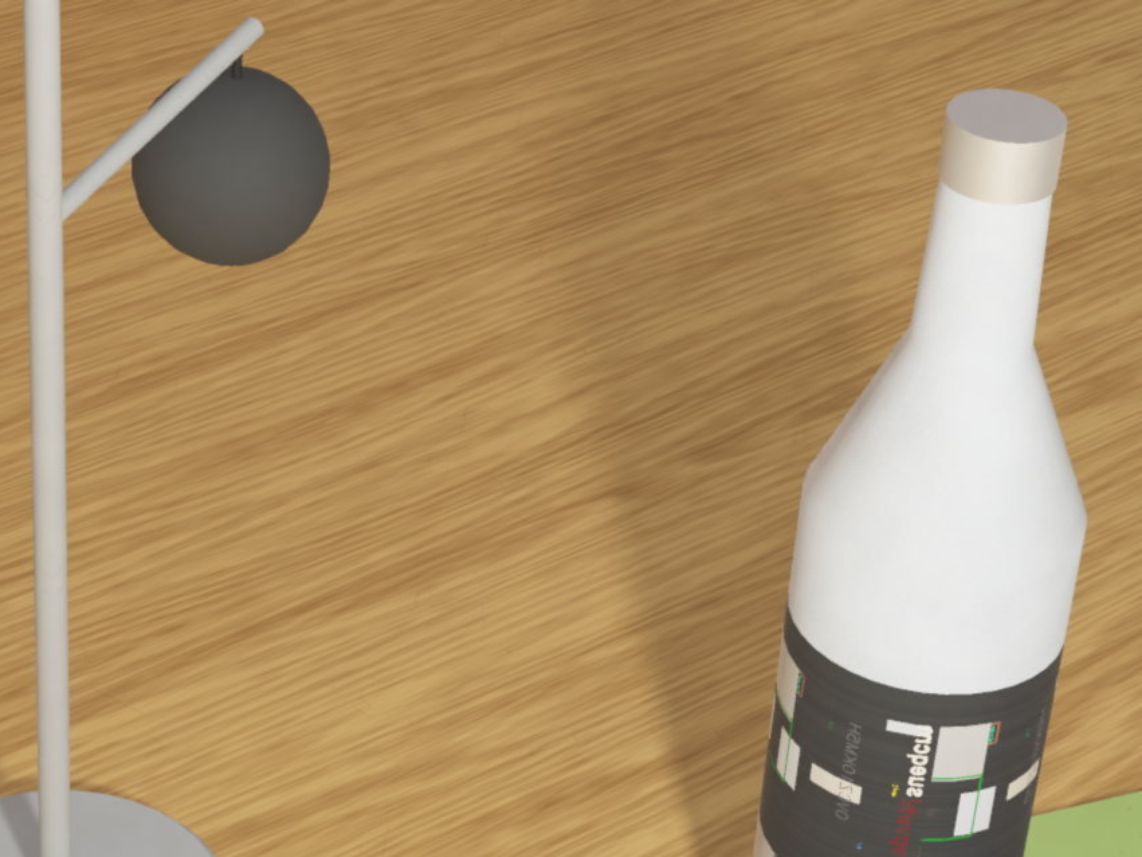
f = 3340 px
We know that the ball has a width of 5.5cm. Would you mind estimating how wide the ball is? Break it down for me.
Actual span ~ 5.5 cm (your figure)
So the width is 5.5 cm.
